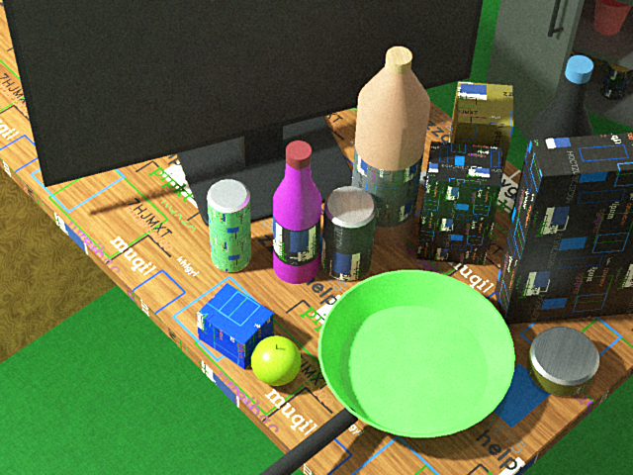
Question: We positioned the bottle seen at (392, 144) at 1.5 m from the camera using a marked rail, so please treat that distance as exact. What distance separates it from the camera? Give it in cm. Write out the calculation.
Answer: Depth = 150.0 cm (as stated)
Answer: 150.0 cm
